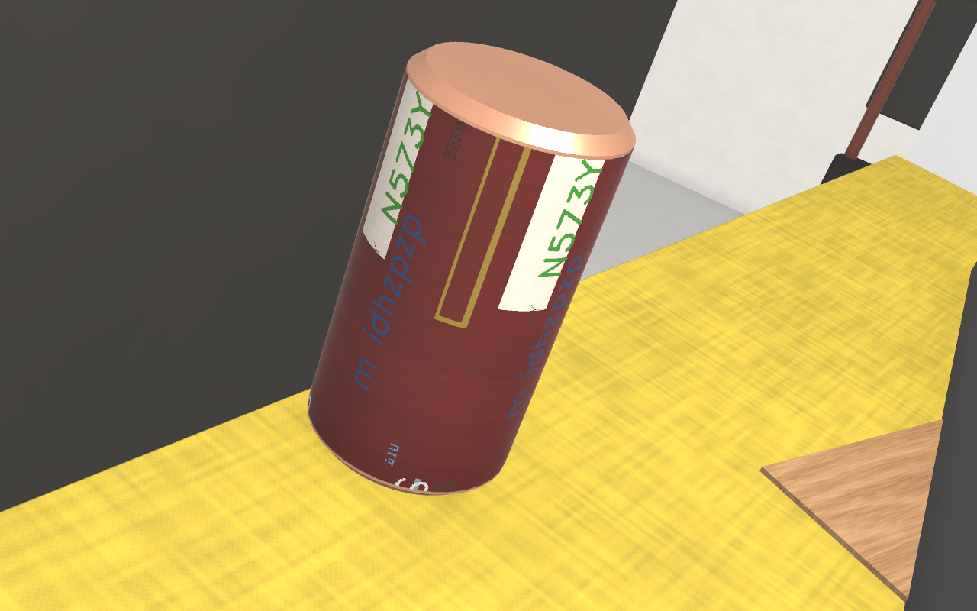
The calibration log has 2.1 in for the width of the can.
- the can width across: 2.1 in
